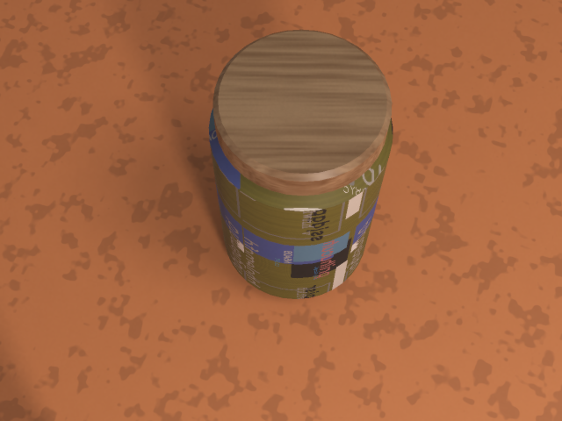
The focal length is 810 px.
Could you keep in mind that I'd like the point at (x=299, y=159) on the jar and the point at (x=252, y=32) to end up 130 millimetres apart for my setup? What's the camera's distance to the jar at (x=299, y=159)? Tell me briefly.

That's 277 millimetres.

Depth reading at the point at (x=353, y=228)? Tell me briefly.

It's 324 millimetres away.

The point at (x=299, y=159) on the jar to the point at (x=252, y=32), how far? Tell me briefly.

I'd say 195 millimetres.

